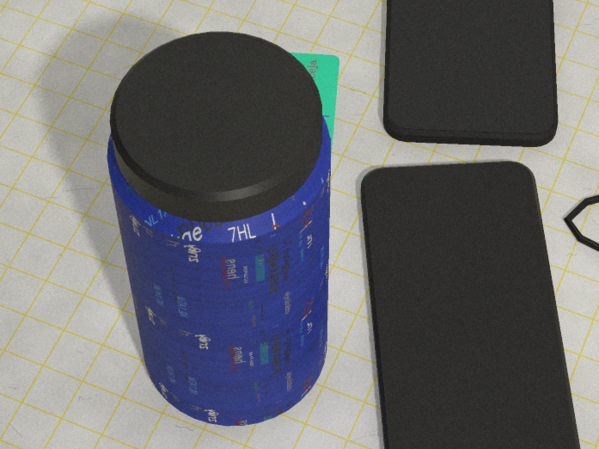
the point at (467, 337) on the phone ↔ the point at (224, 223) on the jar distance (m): 0.155
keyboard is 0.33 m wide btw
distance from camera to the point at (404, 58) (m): 0.658
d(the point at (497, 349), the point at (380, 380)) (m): 0.046
